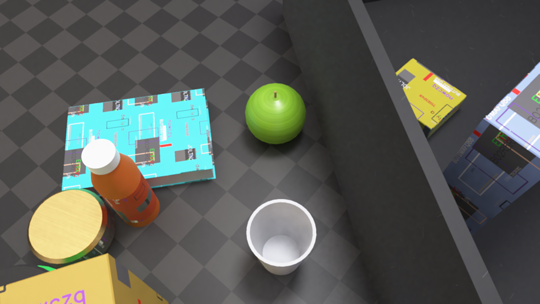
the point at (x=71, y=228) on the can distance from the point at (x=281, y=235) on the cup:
23cm
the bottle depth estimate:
41cm
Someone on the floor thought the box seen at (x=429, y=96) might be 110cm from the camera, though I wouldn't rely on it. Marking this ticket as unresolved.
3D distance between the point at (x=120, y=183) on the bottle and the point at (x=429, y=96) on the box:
38cm
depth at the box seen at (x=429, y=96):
54cm
